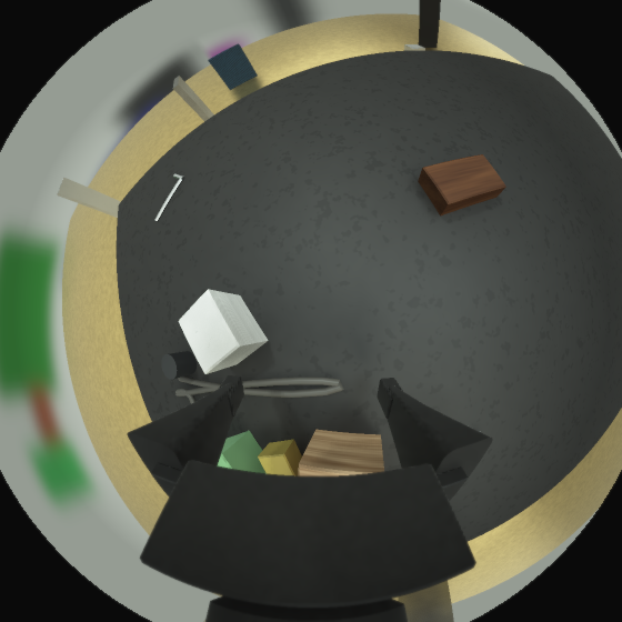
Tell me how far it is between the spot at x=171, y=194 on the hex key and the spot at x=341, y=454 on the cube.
30.4 cm
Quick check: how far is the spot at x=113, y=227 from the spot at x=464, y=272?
284.3 cm
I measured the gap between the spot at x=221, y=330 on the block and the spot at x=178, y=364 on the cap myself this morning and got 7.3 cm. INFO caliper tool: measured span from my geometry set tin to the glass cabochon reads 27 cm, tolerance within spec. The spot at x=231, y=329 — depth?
12.3 cm
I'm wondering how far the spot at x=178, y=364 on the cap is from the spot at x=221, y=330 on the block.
7.3 cm
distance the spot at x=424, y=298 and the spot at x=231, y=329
12.7 cm
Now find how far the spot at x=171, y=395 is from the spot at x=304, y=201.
22.8 cm
